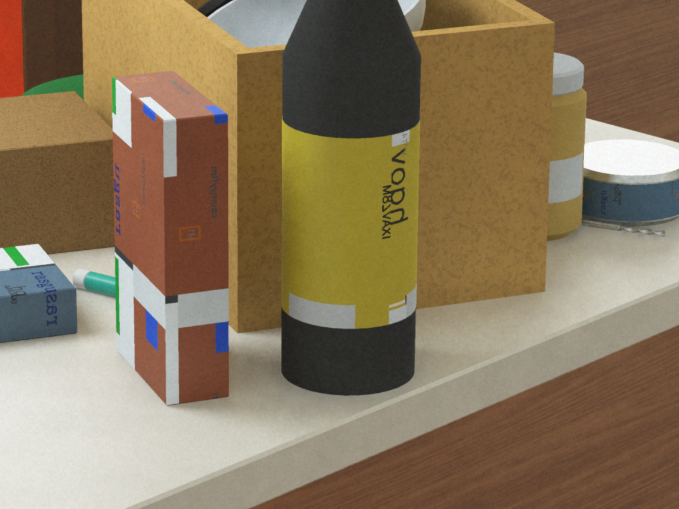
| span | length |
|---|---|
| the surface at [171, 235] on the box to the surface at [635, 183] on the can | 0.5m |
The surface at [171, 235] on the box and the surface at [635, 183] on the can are 0.5m apart.
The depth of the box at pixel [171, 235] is 1.9m.
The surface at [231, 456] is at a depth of 1.8m.
